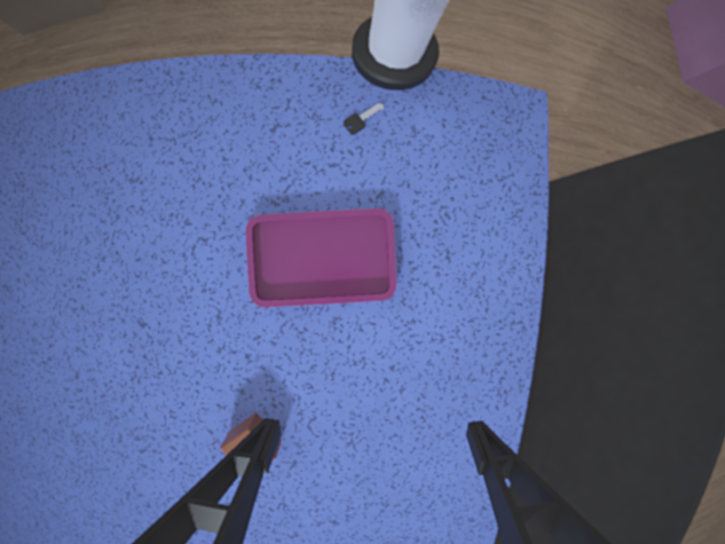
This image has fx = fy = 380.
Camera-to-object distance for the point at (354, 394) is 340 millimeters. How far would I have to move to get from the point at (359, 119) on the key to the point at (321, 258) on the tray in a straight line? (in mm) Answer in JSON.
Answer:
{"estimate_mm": 131}
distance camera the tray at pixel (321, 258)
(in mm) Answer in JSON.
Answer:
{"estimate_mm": 329}
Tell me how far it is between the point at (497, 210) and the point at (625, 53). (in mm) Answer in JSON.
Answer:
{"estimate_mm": 1195}
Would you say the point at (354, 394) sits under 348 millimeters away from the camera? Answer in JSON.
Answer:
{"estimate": true}
